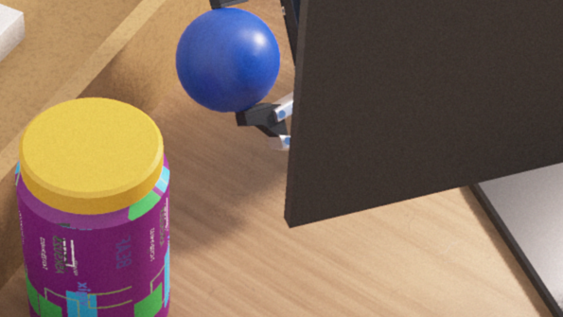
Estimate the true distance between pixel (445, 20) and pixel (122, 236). 18.1 centimetres.
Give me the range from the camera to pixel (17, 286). 79.2 centimetres.
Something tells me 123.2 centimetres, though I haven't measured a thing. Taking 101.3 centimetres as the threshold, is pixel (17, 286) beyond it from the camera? No.
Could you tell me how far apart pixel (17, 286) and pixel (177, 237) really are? 9.5 centimetres.
